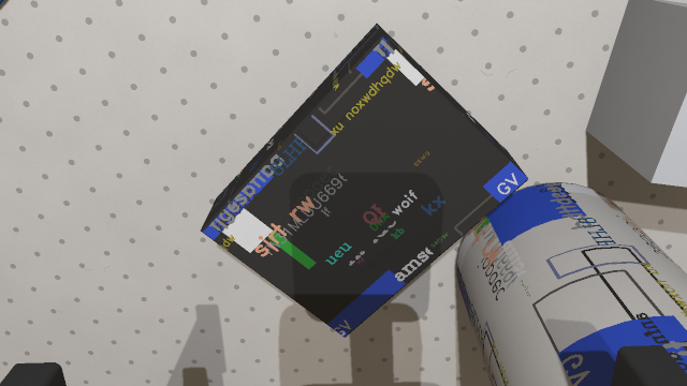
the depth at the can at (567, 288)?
5.8 inches

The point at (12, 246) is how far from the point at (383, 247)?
5.7 inches

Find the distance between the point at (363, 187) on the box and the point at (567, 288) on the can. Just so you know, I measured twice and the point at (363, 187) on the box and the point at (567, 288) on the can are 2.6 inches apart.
2.6 inches

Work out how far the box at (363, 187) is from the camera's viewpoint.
6.9 inches

